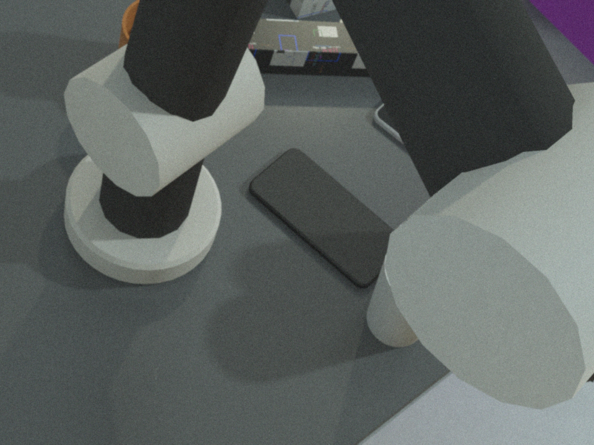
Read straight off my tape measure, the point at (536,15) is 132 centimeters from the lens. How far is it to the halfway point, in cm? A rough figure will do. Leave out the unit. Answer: 66
